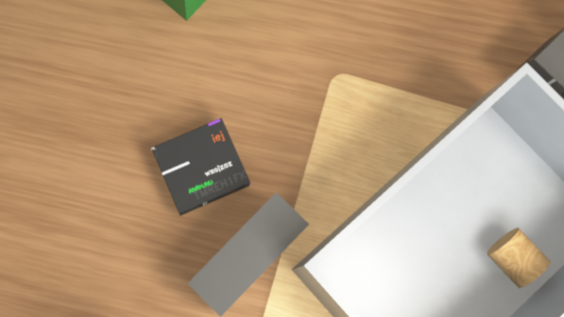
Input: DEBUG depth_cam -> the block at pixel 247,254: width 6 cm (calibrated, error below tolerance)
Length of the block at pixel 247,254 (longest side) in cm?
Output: about 16.4 cm
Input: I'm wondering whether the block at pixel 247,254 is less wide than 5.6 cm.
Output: no
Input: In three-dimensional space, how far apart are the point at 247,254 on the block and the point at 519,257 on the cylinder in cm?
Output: about 36.7 cm
